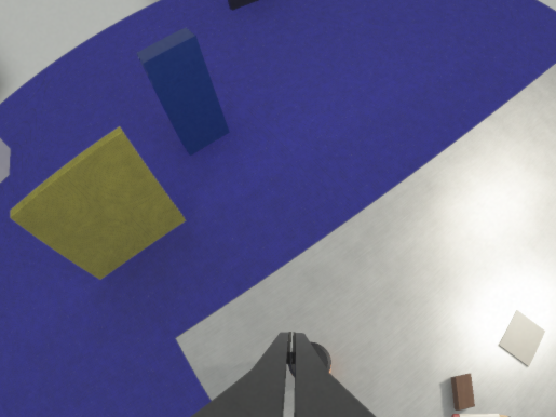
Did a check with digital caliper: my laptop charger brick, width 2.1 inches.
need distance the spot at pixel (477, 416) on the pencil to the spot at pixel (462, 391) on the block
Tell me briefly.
2.2 inches

